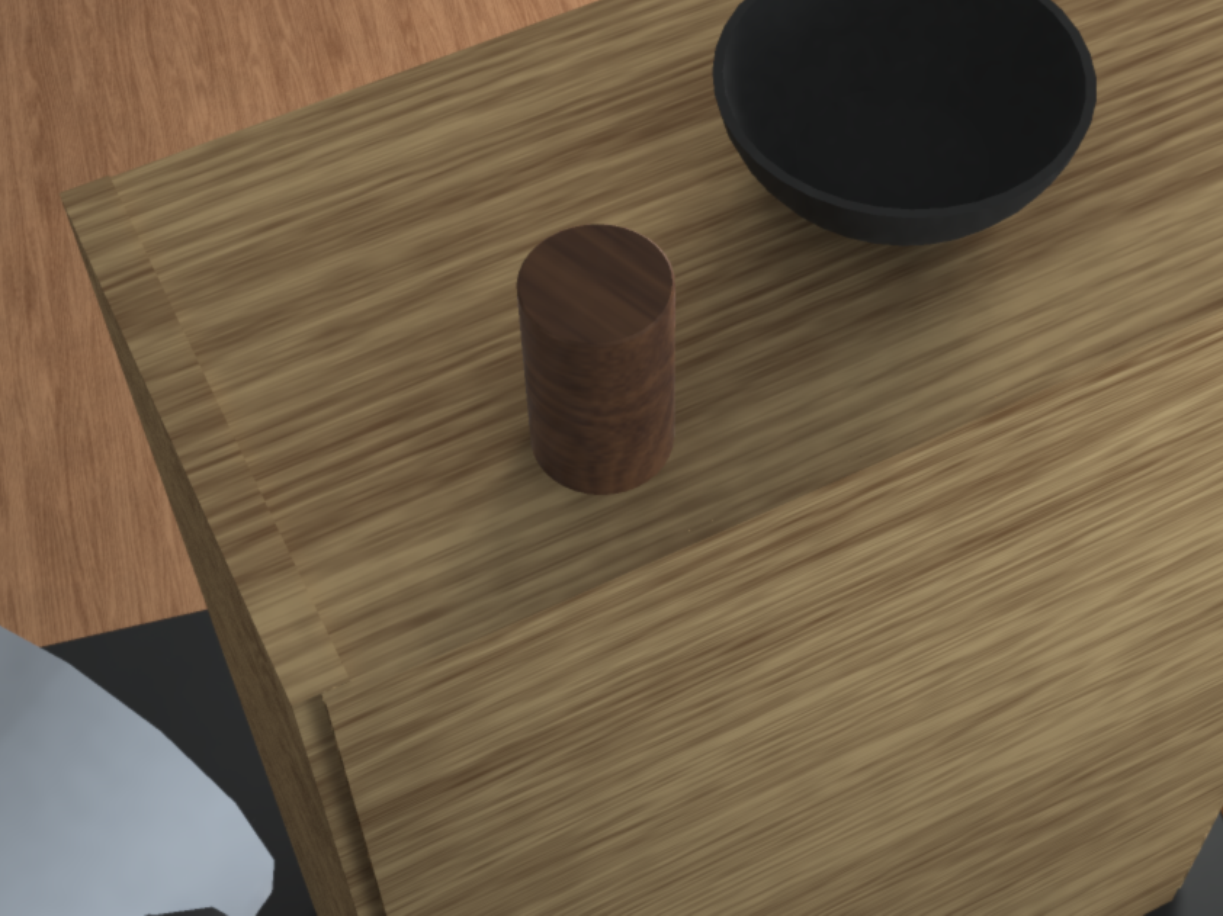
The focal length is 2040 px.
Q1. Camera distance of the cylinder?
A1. ~48.8cm

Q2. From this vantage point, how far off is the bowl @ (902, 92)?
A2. ~61.5cm

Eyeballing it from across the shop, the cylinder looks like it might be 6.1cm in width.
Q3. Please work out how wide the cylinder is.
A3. ~3.7cm

